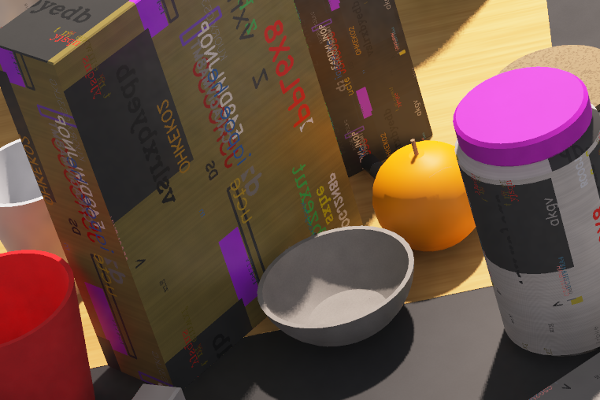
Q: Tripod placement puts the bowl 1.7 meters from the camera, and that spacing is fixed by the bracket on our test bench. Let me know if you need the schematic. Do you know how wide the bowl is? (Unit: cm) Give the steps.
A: Depth ≈ 170.0 cm (from the question)
Opposite edges: (263, 312), (413, 262)
Span in pixels = √((413 − 263)² + (312 − 262)²) = 158 px
Focal length ≈ 2720 px
True span = depth × span in pixels ÷ focal length = 170.0 × 158 ÷ 2720 = 9.9 cm
